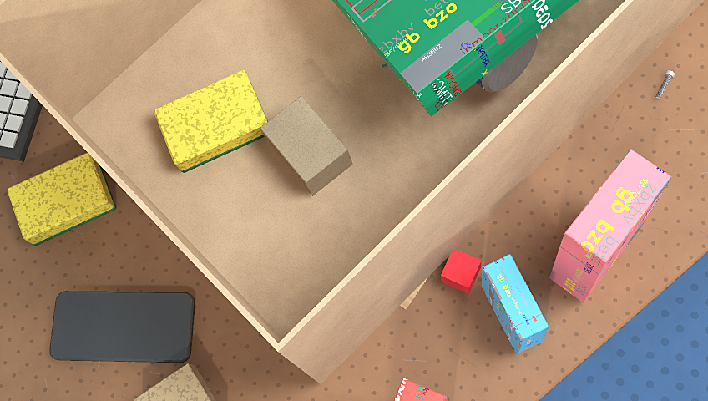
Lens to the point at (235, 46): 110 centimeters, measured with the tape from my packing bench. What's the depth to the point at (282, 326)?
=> roughly 100.2 centimeters
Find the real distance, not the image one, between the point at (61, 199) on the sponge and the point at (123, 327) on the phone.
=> roughly 15.2 centimeters
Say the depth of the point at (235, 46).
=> 110 centimeters
